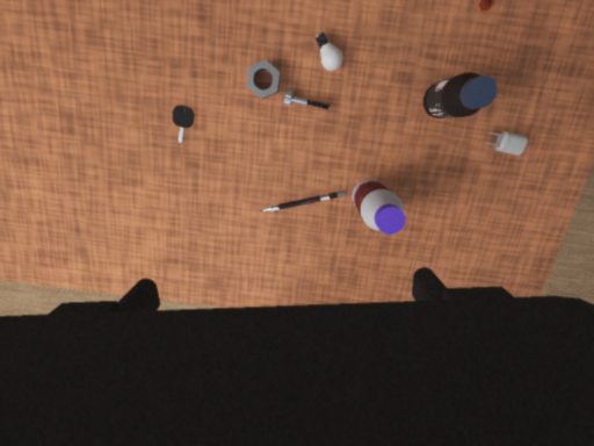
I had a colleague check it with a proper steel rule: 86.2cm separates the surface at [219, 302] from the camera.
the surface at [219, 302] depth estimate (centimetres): 86.2
